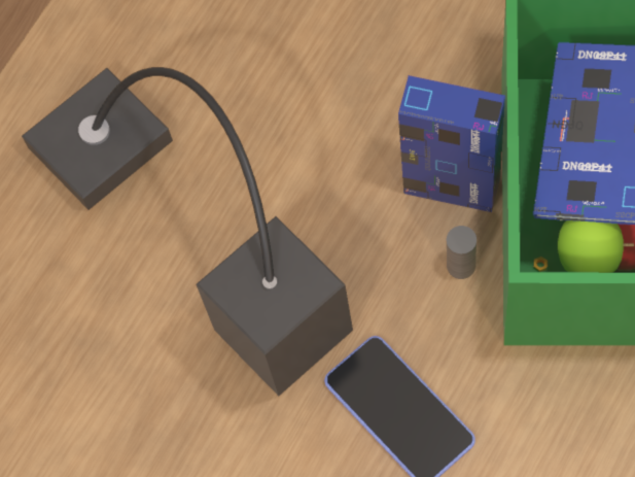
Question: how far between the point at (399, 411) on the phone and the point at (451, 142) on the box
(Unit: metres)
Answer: It comes to 0.26 m.

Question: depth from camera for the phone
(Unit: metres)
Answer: Roughly 1.63 m from the viewpoint.

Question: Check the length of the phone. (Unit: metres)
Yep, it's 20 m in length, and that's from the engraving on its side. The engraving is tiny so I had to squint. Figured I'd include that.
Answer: 20 m can't be right. It looks like about 0.15 m.

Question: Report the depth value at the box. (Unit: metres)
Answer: The depth is 1.57 m.

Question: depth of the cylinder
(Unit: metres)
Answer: About 1.62 m from the camera.

